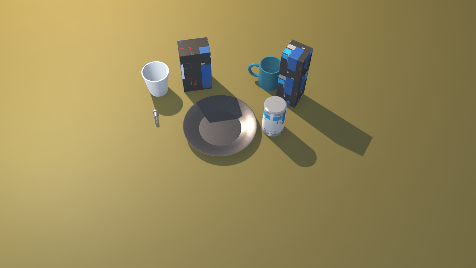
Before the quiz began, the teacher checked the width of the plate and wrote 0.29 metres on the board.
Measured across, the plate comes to 0.29 metres.
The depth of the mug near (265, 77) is 1.92 metres.
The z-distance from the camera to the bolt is 1.88 metres.
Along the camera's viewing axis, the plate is 1.87 metres out.
